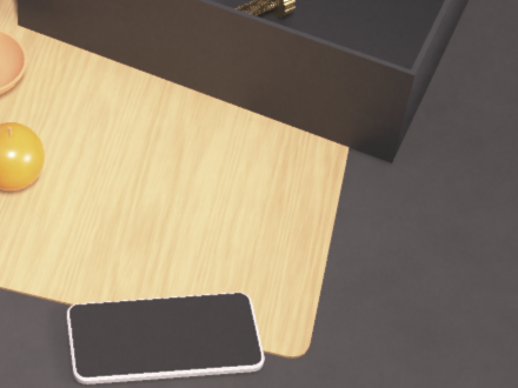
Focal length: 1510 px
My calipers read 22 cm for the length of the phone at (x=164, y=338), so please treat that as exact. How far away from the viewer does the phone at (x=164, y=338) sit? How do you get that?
True size = 22.0 cm (given)
Endpoints: (70, 344), (256, 330)
Apparent size = √((256 − 70)² + (344 − 330)²) = 187 px
Depth = focal length × true size ÷ apparent size = 1510 × 22.0 ÷ 187 = 177.6 cm
